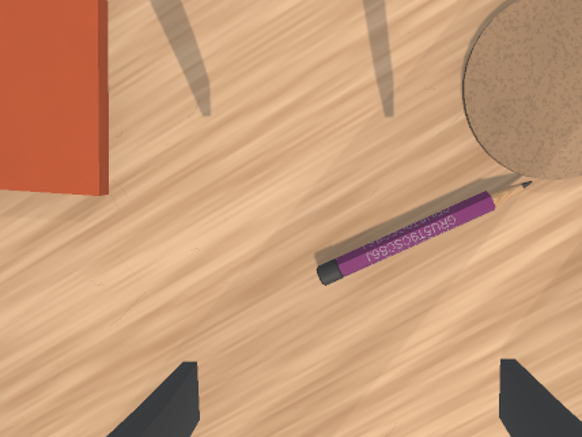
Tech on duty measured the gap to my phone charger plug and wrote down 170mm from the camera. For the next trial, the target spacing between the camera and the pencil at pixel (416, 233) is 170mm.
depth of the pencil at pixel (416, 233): 200mm
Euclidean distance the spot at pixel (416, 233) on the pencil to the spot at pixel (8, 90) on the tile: 209mm
